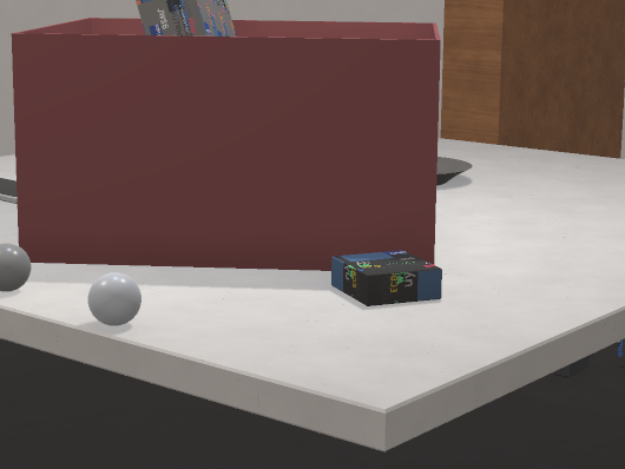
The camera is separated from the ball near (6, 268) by 116.4 centimeters.
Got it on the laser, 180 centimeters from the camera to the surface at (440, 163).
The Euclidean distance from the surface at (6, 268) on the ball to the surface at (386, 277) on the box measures 32.4 centimeters.
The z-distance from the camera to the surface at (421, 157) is 122.8 centimeters.
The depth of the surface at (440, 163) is 180 centimeters.
